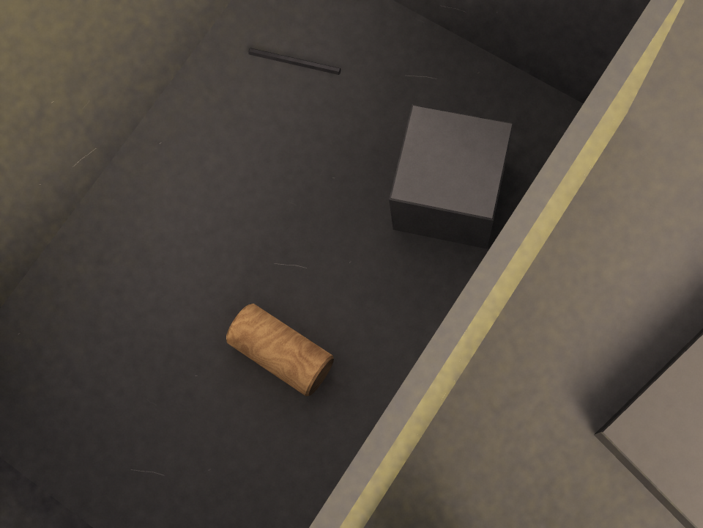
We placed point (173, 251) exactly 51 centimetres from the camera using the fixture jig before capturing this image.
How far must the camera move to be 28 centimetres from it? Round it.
23 centimetres
